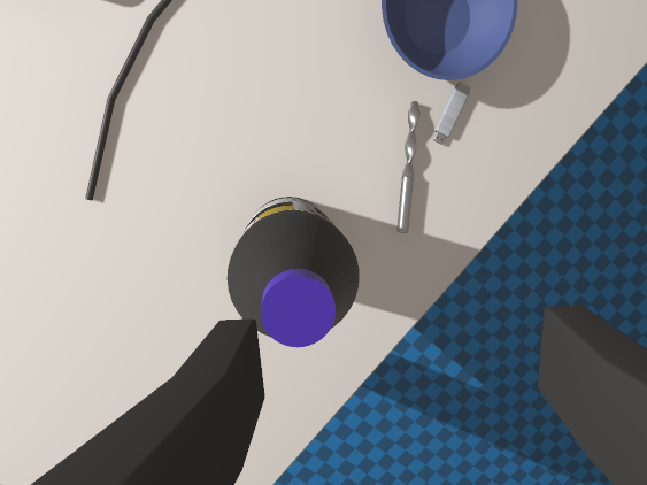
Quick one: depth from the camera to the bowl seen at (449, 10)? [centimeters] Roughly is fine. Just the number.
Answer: 33
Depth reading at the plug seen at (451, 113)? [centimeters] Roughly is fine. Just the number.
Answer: 34
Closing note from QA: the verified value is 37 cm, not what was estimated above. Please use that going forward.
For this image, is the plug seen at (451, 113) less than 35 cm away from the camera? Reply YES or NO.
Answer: NO
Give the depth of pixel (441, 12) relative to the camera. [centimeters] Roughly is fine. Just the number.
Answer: 36
